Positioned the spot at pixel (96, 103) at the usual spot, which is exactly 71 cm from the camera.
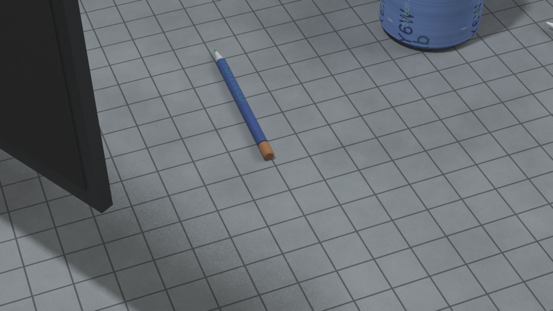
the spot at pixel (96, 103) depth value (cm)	71
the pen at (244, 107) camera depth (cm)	69.3
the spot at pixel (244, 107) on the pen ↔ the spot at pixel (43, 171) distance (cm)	19
